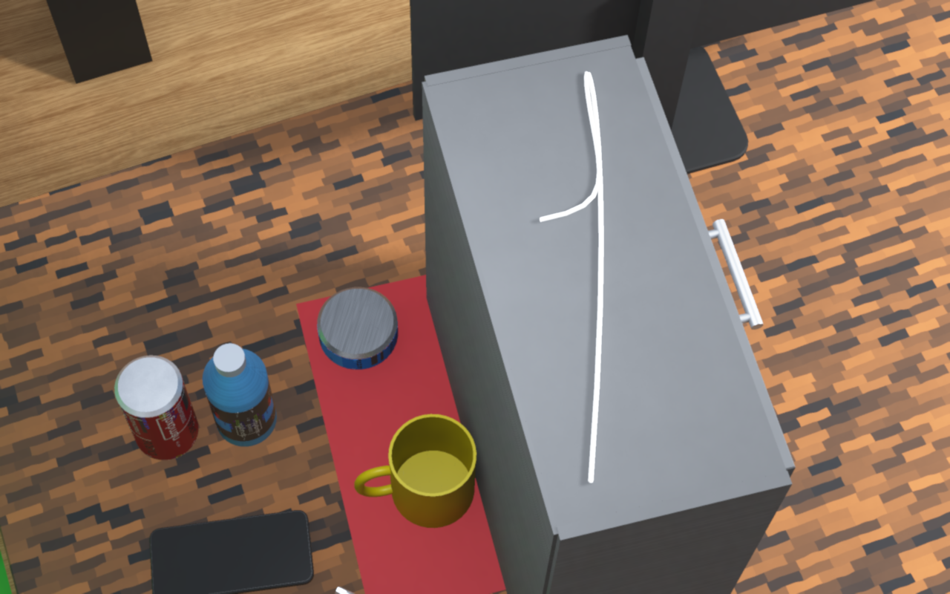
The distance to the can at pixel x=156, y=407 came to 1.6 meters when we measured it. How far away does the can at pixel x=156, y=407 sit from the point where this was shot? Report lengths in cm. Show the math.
Distance from the camera ≈ 160.0 cm (your figure)
So the depth is 160.0 cm.
